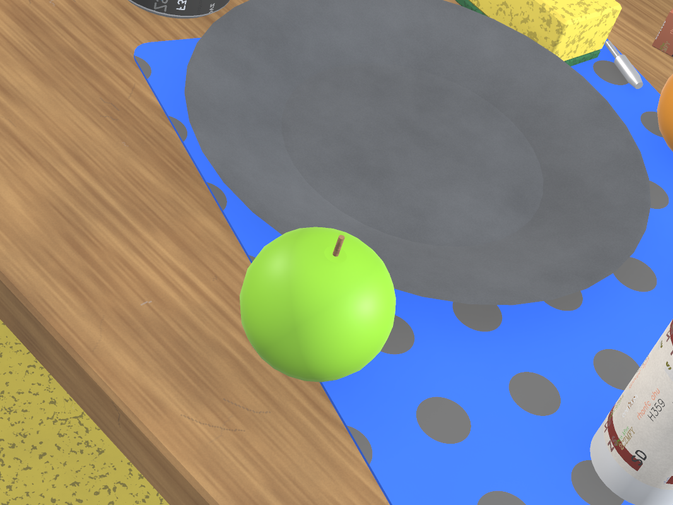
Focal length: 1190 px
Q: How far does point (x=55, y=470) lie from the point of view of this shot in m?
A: 1.364m
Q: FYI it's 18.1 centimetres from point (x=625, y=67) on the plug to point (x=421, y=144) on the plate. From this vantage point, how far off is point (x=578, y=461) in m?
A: 0.521m
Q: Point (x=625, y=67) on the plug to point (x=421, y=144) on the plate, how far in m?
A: 0.181m
